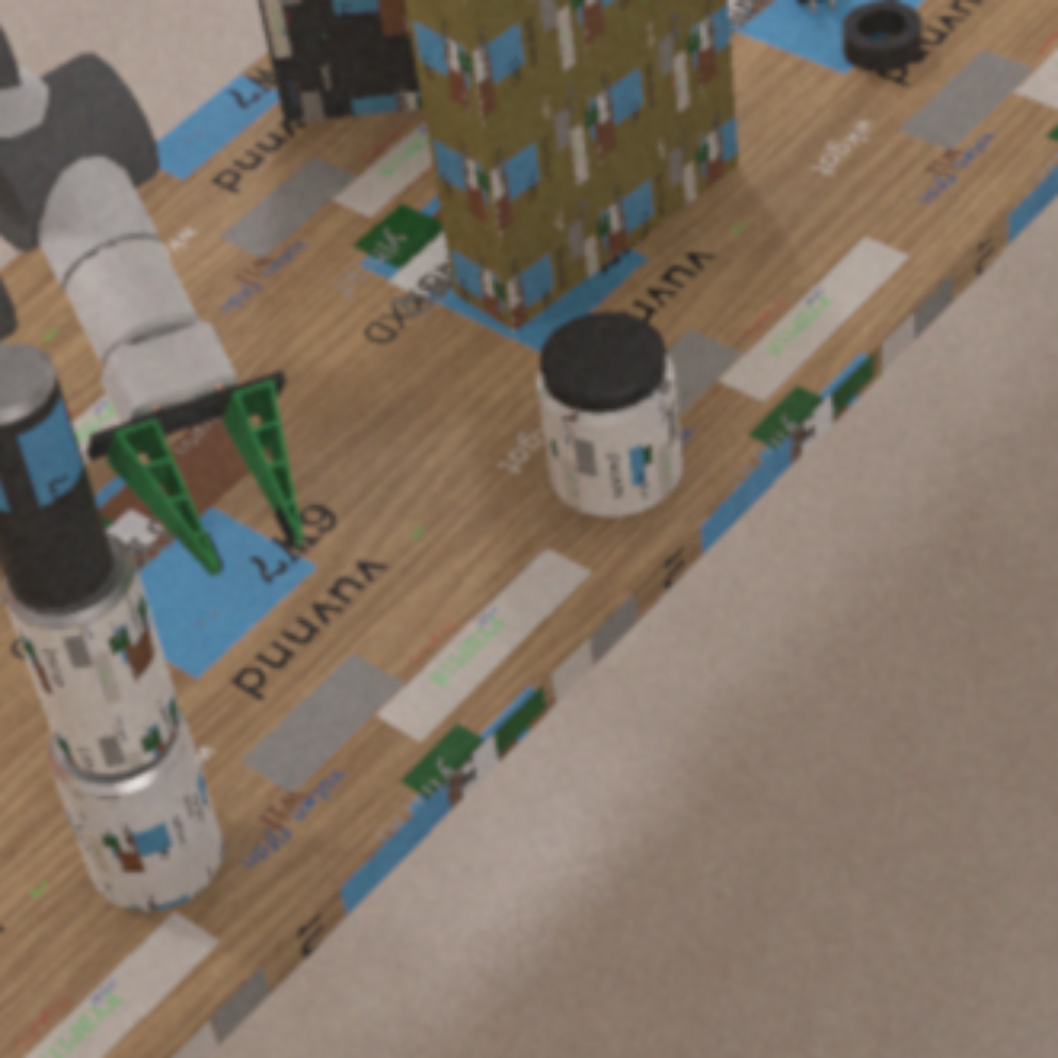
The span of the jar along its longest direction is 0.11 meters.
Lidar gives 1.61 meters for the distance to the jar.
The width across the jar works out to 0.07 meters.
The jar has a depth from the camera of 1.61 meters.
